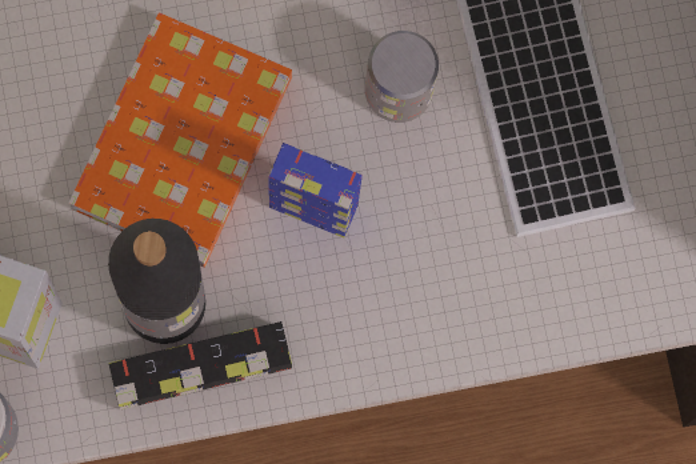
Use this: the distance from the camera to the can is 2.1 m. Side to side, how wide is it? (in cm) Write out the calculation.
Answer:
Depth: about 210.0 cm (as stated)
Opposite edges: (366, 71), (435, 81)
Apparent size = sqrt((435 - 366)^2 + (81 - 71)^2) = 70 px
Focal length: about 2490 px
Real size = depth * apparent size / focal length = 210.0 * 70 / 2490 = 5.9 cm
